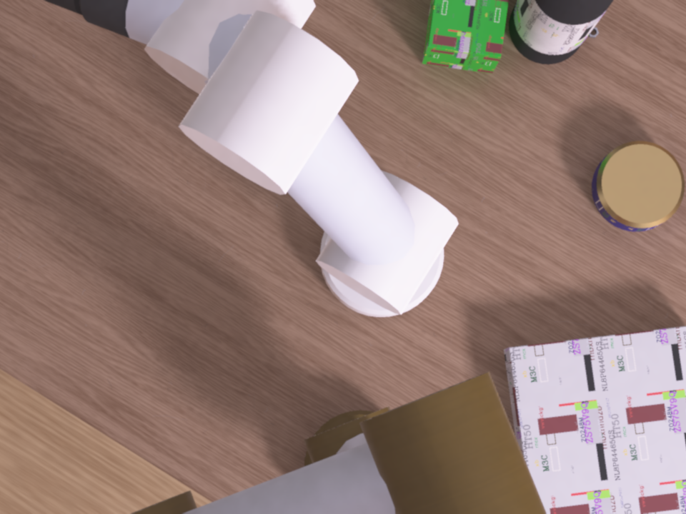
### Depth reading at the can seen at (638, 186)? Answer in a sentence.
I'd estimate 1.492 metres.

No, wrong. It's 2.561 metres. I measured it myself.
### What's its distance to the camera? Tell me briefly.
From what you told me, 2.561 metres.

